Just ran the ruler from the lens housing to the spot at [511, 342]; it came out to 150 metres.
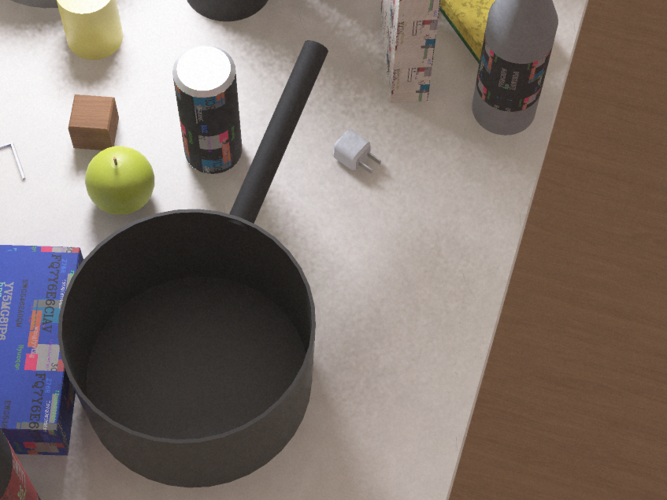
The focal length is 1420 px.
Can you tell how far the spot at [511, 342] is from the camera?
About 2.245 metres, going by the photo. Is 150 metres a typo?
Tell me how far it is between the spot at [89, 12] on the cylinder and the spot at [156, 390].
0.355 metres
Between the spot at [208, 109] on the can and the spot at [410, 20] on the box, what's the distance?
0.191 metres
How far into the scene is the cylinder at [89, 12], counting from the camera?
1.288 metres
